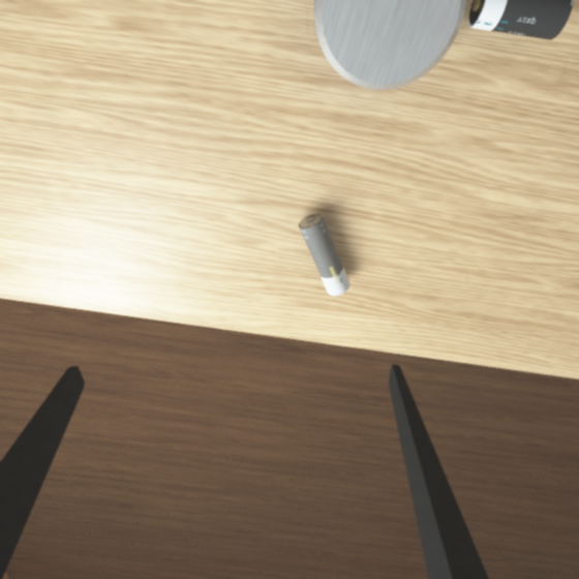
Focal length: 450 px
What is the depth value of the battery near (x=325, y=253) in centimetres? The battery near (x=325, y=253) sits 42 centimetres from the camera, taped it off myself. 42
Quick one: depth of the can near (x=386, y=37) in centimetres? 30.1
